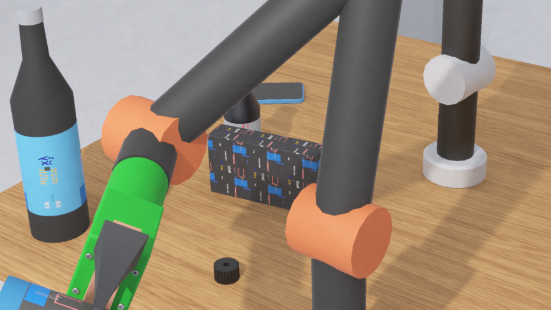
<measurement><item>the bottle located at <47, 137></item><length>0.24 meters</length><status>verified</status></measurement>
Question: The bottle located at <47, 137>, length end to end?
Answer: 0.24 meters

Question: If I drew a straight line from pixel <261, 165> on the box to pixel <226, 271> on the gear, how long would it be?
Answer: 0.143 meters

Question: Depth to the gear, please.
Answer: 0.83 meters

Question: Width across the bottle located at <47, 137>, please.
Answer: 0.058 meters

